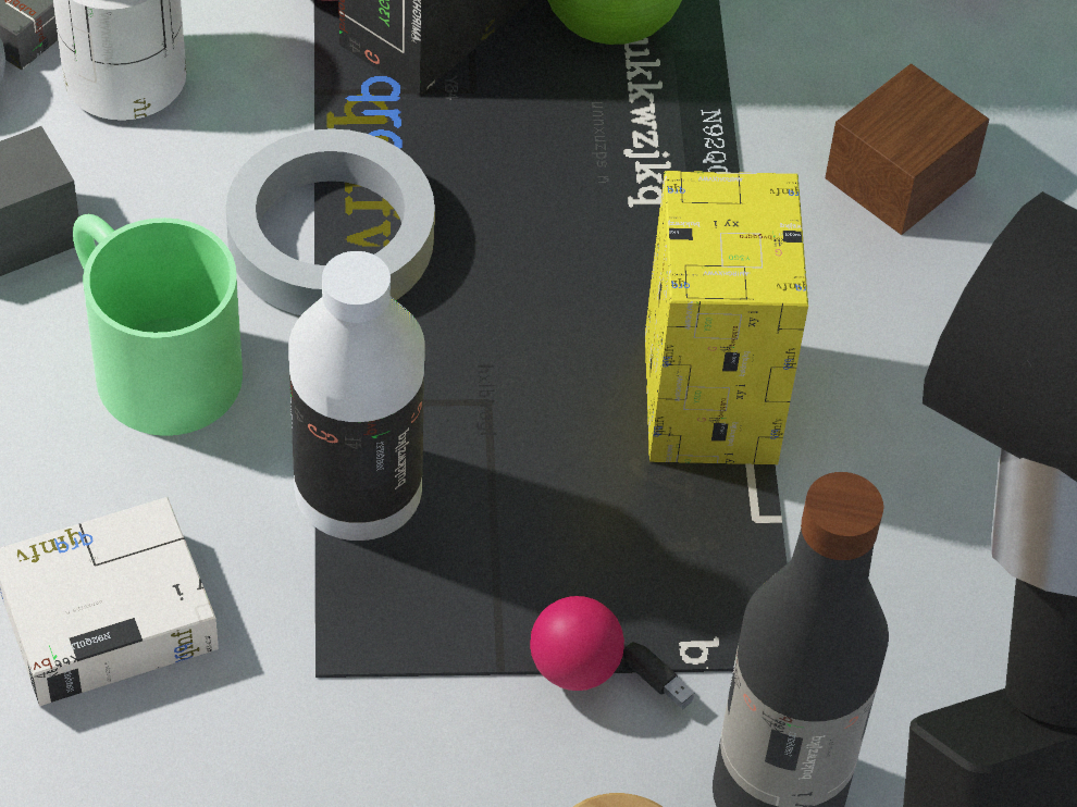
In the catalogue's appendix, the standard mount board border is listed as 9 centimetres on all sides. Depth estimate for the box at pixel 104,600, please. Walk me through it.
Actual span ~ 8.7 cm
Edge pixels: (14, 628), (196, 570)
Span in pixels = sqrt((196 - 14)**2 + (628 - 570)**2) = 191 px
Focal length ~ 2870 px
Distance from the camera = focal length * actual span / span in pixels = 2870 * 8.7 / 191 = 130.7 cm
